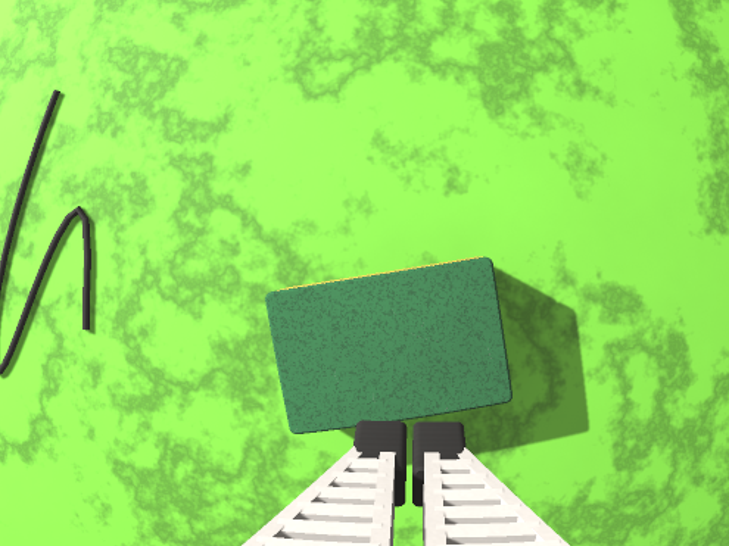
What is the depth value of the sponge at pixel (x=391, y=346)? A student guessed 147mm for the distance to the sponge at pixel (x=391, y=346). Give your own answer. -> about 217mm
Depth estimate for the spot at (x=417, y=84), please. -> about 250mm
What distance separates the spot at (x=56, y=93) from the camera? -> about 262mm
